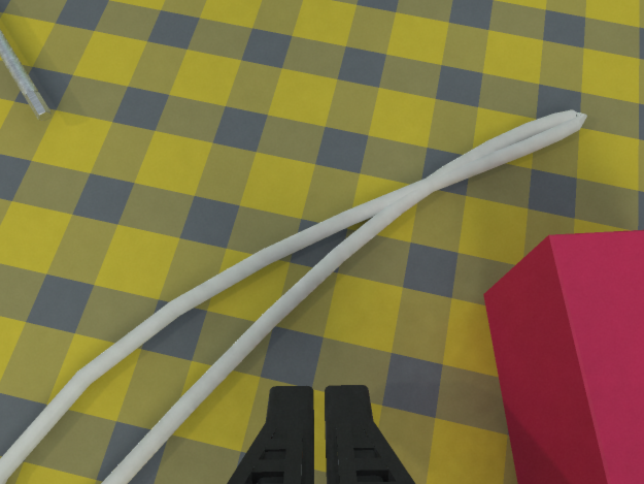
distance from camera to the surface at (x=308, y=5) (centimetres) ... 20.7
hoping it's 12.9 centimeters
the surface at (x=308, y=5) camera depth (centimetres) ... 20.7
